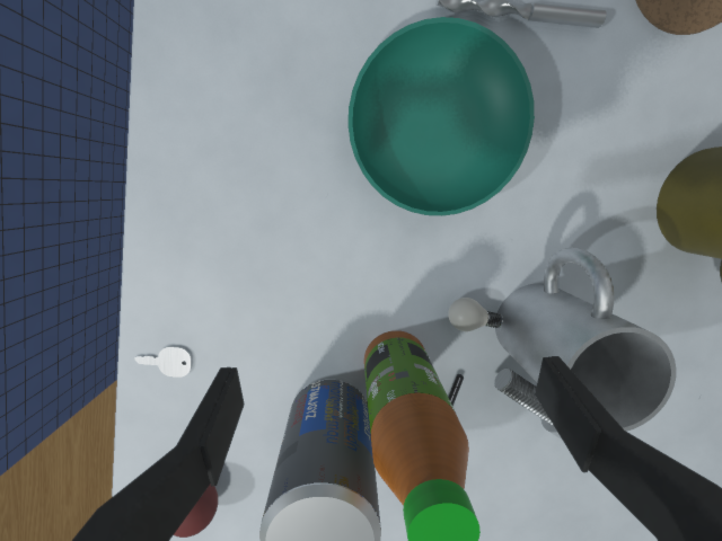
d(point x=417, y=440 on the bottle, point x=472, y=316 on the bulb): 12.1 centimetres.
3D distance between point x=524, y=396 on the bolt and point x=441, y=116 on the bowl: 22.1 centimetres.
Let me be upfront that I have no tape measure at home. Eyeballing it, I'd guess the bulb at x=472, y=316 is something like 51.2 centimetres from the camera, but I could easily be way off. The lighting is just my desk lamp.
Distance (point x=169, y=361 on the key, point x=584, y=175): 35.3 centimetres.
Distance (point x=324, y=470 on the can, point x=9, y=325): 59.4 centimetres.
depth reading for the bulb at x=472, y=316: 28.2 centimetres.
